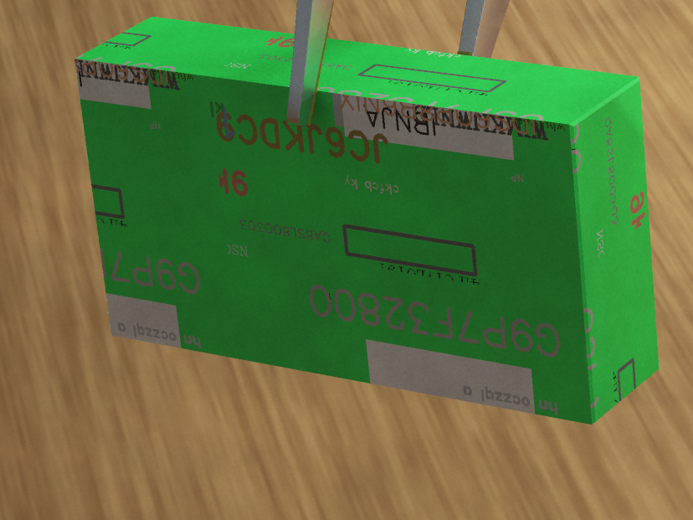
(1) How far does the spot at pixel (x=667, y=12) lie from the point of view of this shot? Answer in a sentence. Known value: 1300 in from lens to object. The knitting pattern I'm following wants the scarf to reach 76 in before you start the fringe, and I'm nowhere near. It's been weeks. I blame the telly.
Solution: I think there's been a mix-up: it looks like 62.9 in, not 1300 in.
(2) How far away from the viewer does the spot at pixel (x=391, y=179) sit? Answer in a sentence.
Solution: The camera is 38.6 in from the spot at pixel (x=391, y=179).
